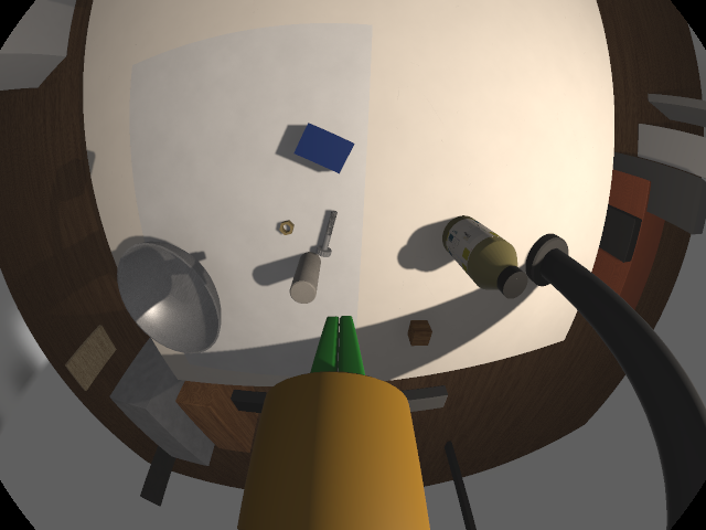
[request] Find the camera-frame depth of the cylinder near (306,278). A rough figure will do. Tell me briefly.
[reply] 10 inches.
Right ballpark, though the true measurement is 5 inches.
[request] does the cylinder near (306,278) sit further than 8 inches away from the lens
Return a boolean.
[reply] False
